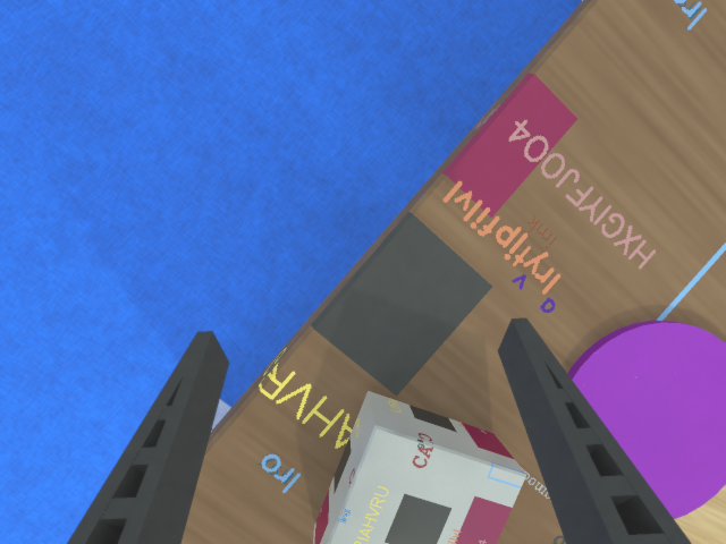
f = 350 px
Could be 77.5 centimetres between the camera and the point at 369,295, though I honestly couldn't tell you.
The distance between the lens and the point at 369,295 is 13.9 centimetres.
